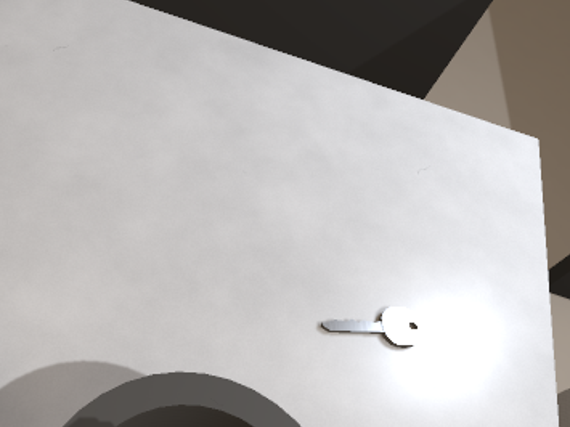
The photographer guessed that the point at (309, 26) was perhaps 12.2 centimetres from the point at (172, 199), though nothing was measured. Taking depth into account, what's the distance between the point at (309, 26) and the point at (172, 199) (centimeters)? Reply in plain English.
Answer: ~38.8 centimetres
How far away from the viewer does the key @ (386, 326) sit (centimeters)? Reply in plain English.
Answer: Around 28.7 centimetres.
